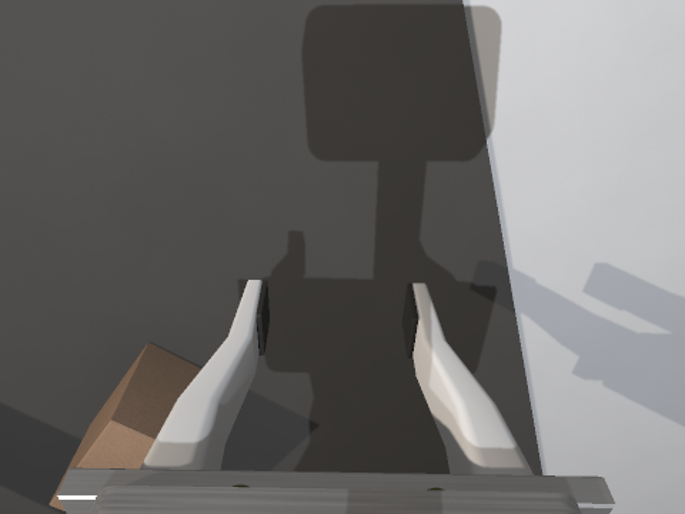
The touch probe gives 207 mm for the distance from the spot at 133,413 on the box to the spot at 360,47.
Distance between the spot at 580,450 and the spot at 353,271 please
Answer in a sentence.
As the crow flies, the spot at 580,450 to the spot at 353,271 is 213 mm.
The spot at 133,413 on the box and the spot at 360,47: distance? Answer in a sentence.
Taking depth into account, the spot at 133,413 on the box and the spot at 360,47 are 207 mm apart.
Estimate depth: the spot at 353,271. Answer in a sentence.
Along the camera's viewing axis, the spot at 353,271 is 277 mm out.
